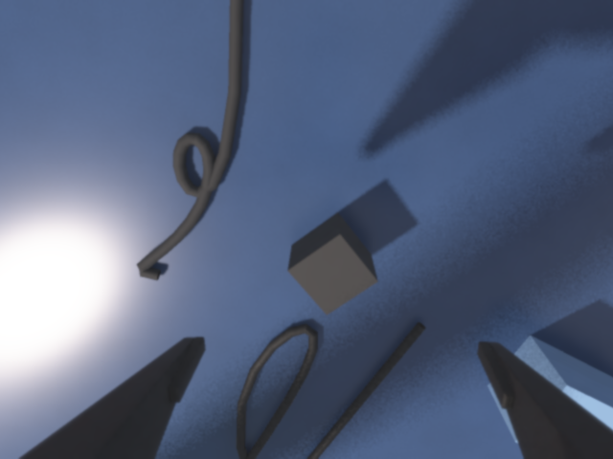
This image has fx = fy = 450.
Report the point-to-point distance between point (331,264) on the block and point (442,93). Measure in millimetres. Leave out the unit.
73
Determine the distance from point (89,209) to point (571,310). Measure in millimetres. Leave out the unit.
203
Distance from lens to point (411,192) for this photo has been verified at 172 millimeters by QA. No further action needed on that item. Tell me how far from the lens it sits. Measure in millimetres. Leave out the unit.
172
